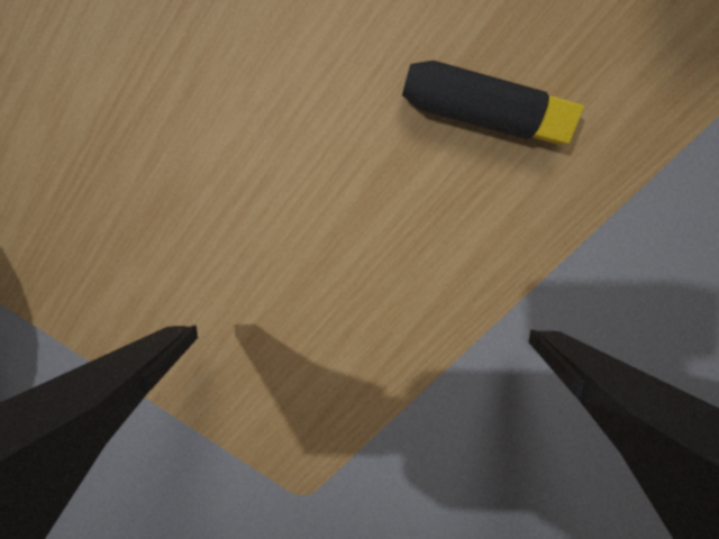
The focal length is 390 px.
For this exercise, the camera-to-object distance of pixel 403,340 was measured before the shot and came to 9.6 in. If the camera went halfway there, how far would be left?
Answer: 4.8 in
